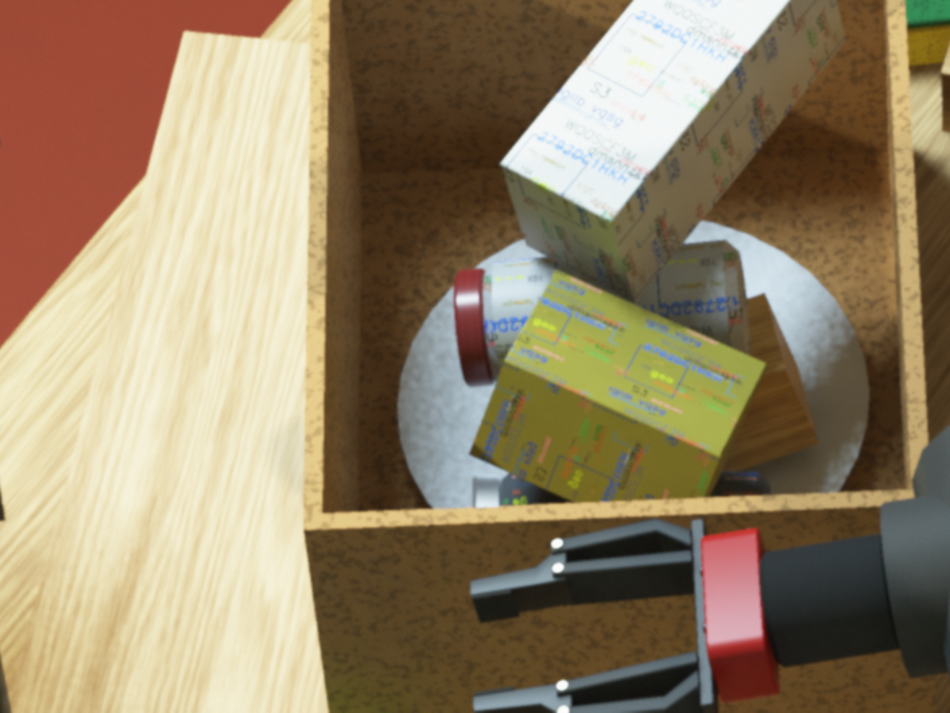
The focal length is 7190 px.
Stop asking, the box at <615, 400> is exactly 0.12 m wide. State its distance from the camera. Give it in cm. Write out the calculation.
Real span = 12.0 cm (your figure)
Edges: (506, 359), (726, 458)
Span in pixels = sqrt((726 - 506)^2 + (458 - 359)^2) = 241 px
Distance = focal length * real span / span in pixels = 7190 * 12.0 / 241 = 358.0 cm
